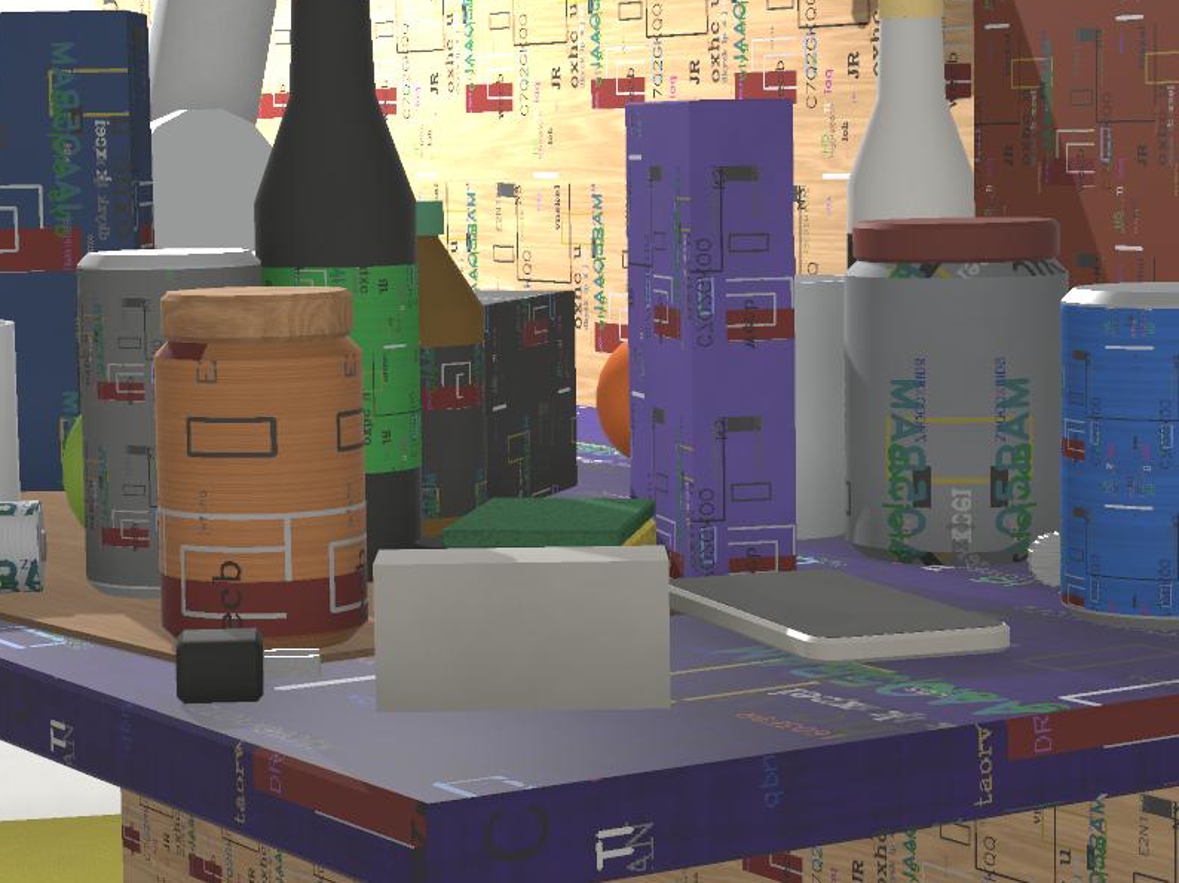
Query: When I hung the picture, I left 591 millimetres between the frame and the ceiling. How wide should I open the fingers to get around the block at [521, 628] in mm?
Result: 47 mm
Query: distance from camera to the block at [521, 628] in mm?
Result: 901 mm
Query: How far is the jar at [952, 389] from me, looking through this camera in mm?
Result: 1168 mm
